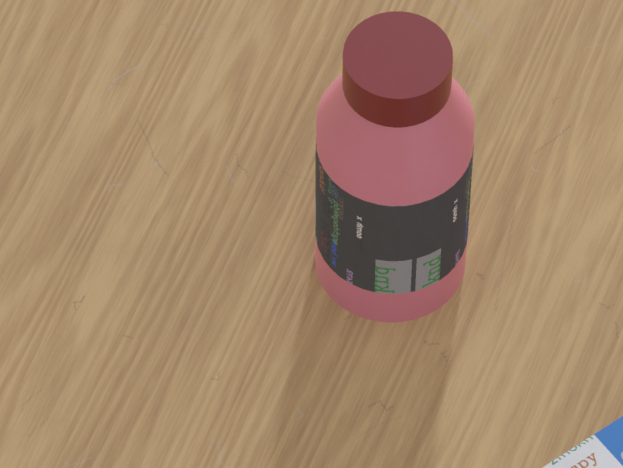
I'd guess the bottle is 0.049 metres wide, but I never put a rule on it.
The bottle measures 0.043 metres across.
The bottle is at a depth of 1.035 metres.
